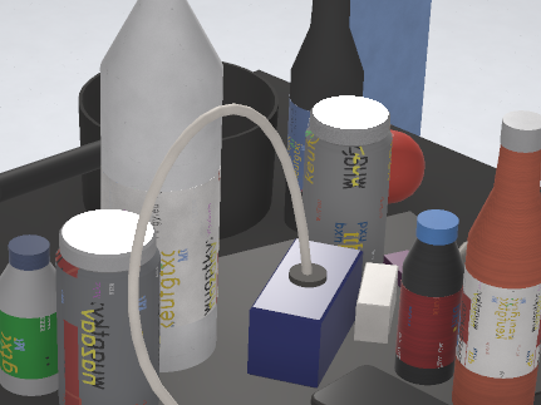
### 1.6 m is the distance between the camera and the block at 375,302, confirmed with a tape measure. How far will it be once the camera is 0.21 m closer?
1.39 m

